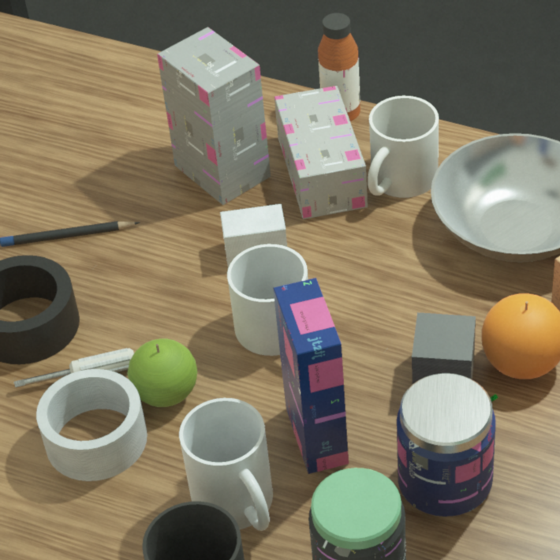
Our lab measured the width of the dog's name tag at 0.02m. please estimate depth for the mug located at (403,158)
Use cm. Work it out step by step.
Actual size ≈ 10.9 cm
Opposite edges: (402, 197), (405, 96)
Size in pixels = √((405 - 402)² + (197 - 96)²) = 101 px
Focal length ≈ 1560 px
Depth = focal length · actual size / size in pixels = 1560 · 10.9 / 101 = 168.4 cm
